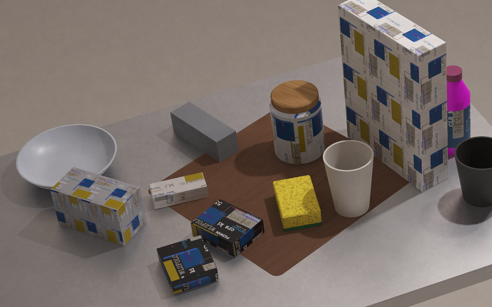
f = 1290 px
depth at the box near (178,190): 2.13 m
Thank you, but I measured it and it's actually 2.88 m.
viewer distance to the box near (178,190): 2.88 m
